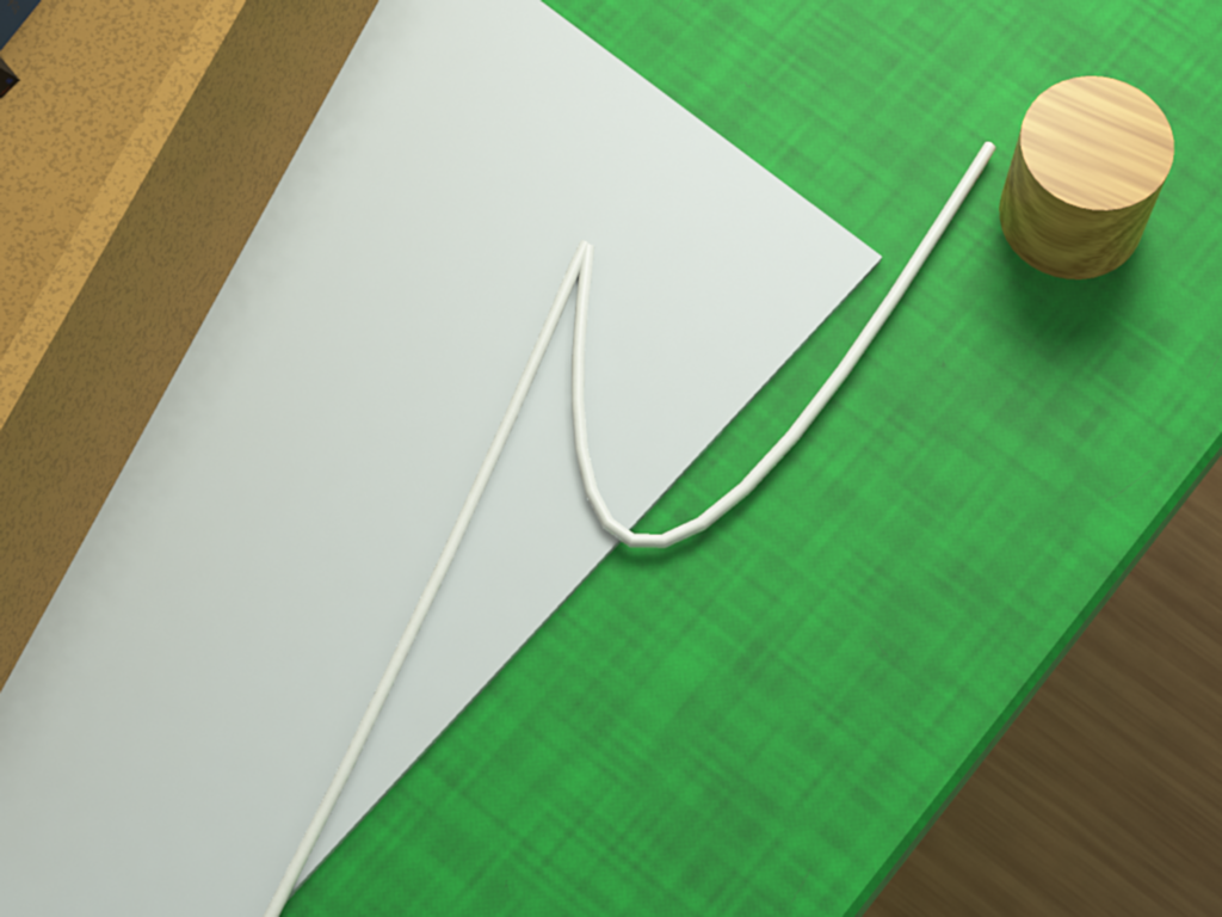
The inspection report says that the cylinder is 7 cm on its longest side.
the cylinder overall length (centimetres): 7
